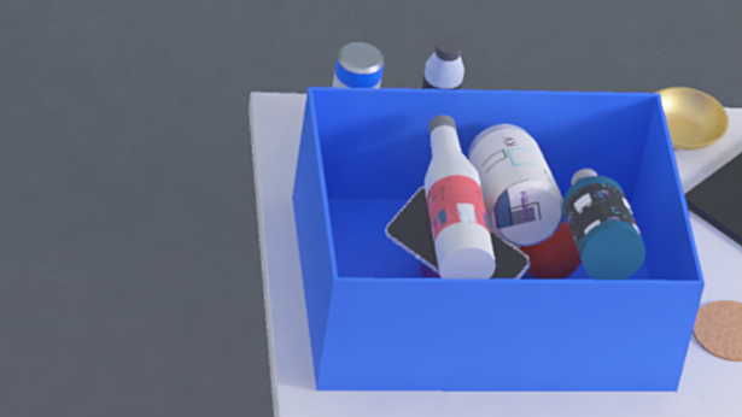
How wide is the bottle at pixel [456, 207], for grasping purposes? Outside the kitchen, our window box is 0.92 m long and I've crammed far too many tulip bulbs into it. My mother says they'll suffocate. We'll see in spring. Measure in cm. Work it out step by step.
Distance from the camera ≈ 396.6 cm
Edge pixels: (427, 203), (481, 194)
Span in pixels = √((481 - 427)² + (203 - 194)²) = 55 px
Focal length ≈ 3670 px
Physical span = distance from the camera × span in pixels / focal length = 396.6 × 55 / 3670 = 5.9 cm
